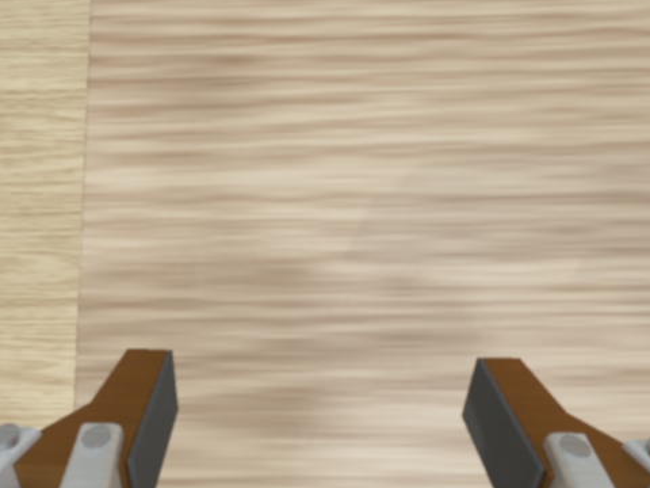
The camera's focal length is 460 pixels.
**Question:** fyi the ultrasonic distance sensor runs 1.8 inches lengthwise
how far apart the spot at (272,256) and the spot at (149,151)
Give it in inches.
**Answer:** about 2.3 inches

